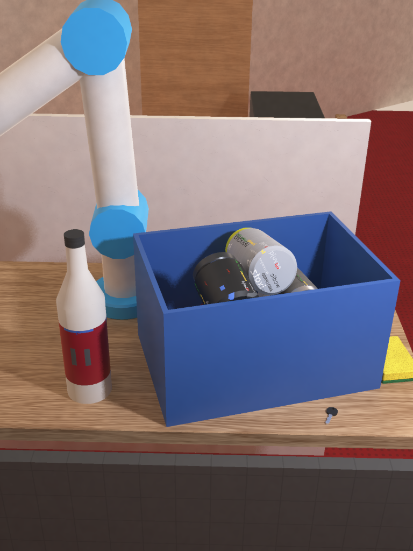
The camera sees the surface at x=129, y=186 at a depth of 122 cm.
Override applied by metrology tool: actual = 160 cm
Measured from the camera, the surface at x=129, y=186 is 160 cm away.
